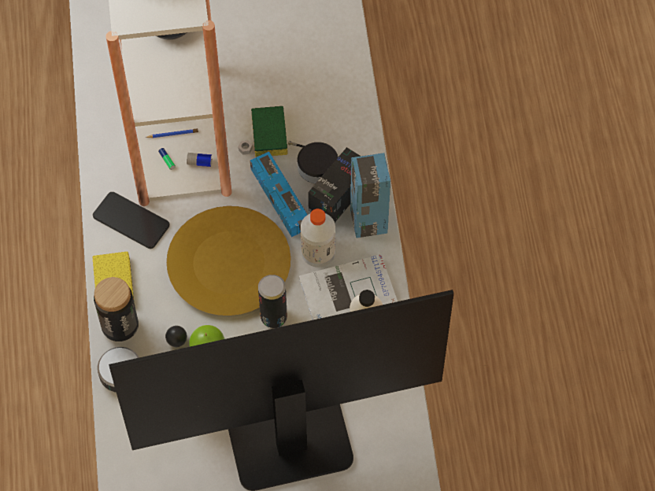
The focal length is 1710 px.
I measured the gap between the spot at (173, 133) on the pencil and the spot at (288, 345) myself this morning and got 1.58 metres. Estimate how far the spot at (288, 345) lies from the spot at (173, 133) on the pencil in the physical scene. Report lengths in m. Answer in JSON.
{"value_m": 1.58}
